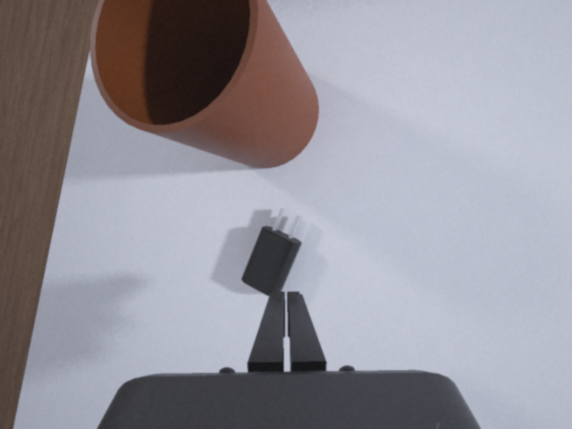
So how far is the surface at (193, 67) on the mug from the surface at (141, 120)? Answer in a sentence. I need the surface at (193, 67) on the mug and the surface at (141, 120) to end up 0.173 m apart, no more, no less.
It comes to 0.074 m.

